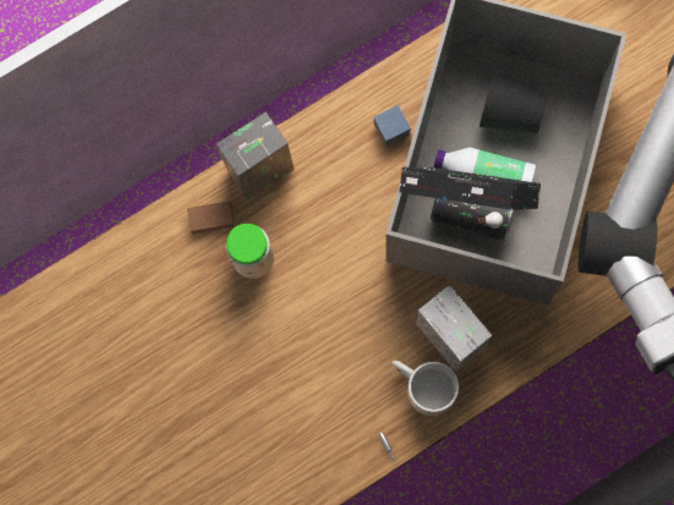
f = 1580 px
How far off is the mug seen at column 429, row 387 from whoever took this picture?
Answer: roughly 2.4 metres
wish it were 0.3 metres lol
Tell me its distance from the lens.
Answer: roughly 2.4 metres
